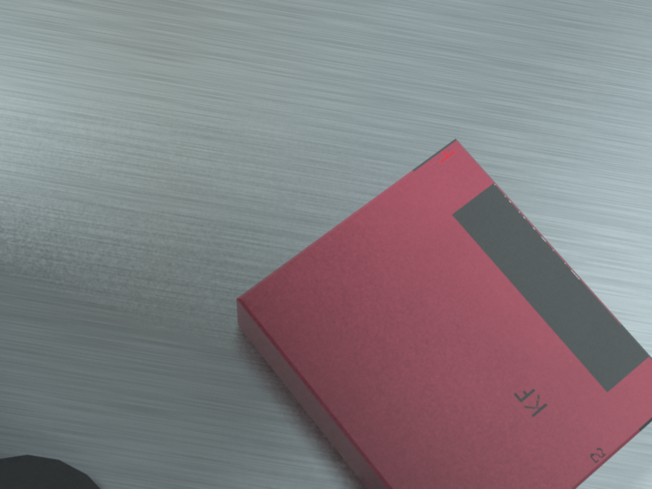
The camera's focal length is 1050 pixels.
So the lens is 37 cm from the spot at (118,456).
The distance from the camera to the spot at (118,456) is 37 cm.
